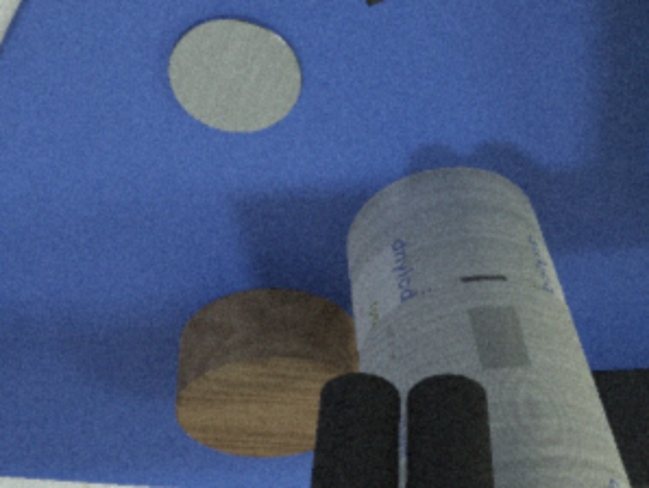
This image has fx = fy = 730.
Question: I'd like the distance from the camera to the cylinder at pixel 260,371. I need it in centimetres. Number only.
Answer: 16.9

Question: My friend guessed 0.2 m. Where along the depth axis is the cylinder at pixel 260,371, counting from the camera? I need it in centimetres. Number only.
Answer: 16.9

